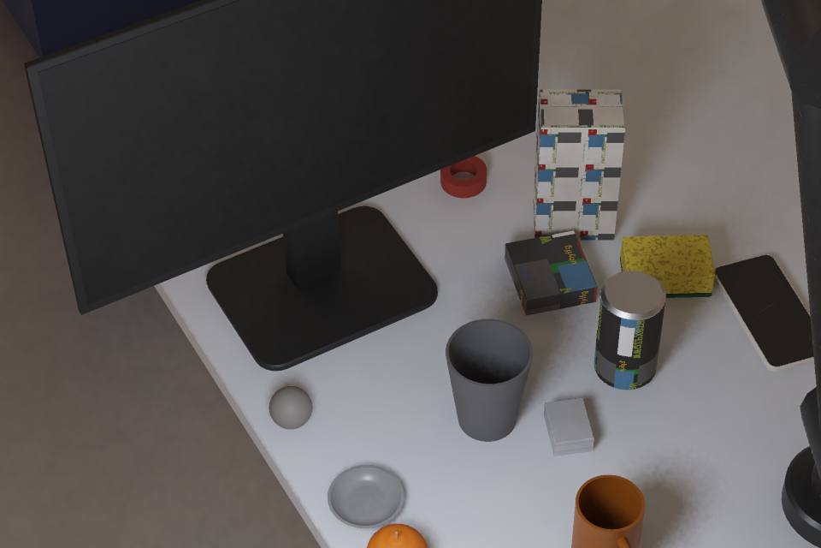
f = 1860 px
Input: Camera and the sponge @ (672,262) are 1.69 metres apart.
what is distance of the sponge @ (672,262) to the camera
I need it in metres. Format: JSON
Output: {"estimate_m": 1.69}
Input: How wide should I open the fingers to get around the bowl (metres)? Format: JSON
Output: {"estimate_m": 0.06}
